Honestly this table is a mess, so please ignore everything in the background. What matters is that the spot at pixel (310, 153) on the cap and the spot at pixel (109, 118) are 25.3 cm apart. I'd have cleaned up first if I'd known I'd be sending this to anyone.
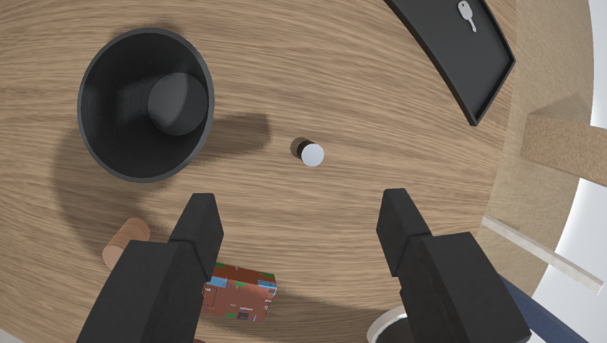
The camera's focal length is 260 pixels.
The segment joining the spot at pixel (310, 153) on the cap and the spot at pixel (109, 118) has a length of 25.3 cm.
